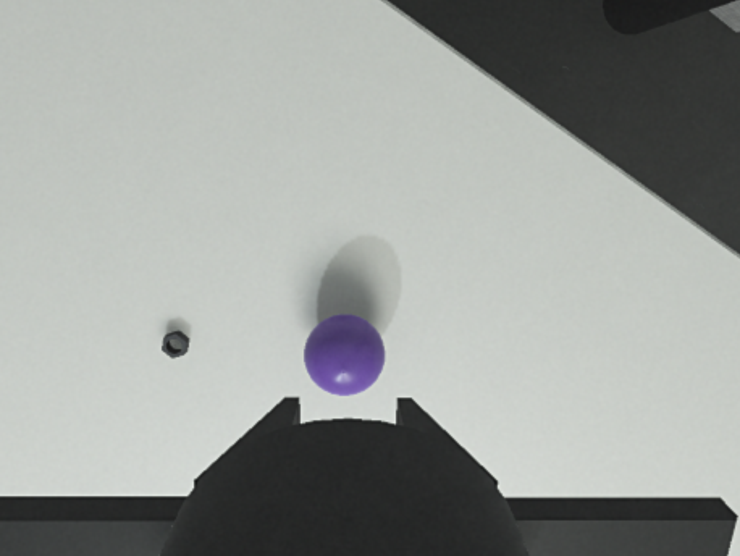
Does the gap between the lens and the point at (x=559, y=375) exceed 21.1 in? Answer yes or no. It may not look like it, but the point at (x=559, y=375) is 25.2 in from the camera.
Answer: yes
